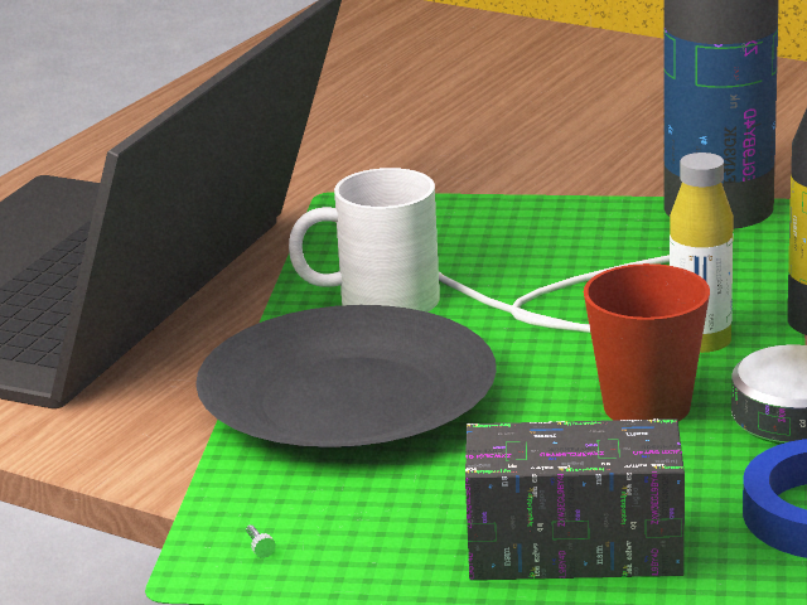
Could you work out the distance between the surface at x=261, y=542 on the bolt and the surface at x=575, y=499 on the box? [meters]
about 0.2 meters
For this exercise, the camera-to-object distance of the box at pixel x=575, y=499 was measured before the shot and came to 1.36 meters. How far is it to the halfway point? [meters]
0.68 meters
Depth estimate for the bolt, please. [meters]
about 1.41 meters
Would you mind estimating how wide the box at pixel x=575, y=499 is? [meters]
about 0.12 meters
